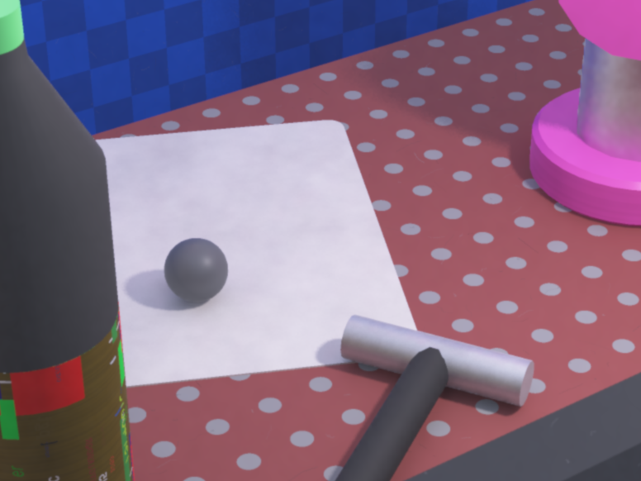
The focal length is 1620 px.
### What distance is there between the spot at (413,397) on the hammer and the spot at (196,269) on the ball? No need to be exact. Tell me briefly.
Estimated: 17 cm.

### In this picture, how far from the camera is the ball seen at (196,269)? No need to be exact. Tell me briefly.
Around 99 cm.

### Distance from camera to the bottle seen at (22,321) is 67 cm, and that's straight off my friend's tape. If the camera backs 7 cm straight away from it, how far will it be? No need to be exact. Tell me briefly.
That would be 74 cm.

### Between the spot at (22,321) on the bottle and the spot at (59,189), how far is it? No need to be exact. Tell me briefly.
Straight line: 6 cm.

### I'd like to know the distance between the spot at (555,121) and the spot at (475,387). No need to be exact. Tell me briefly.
I get 26 cm.

